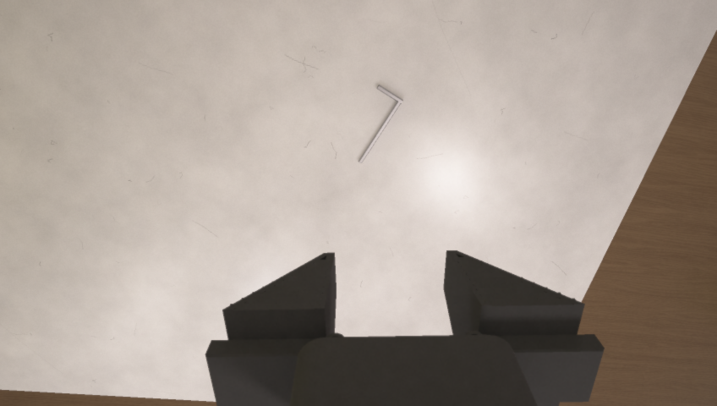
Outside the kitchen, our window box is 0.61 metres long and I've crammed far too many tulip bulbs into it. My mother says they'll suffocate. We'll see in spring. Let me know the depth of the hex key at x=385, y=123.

around 0.325 metres

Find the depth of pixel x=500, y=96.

around 0.325 metres

